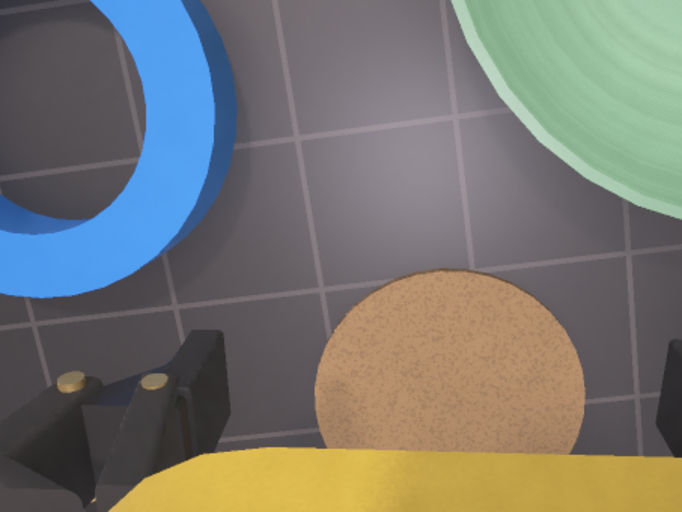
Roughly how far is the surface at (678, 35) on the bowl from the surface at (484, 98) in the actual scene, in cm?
around 6 cm
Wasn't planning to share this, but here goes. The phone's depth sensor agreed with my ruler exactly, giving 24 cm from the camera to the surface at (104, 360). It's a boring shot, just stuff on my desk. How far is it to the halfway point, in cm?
12 cm
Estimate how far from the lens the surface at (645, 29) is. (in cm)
around 18.9 cm
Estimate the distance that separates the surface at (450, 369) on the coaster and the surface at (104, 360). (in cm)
around 12.3 cm
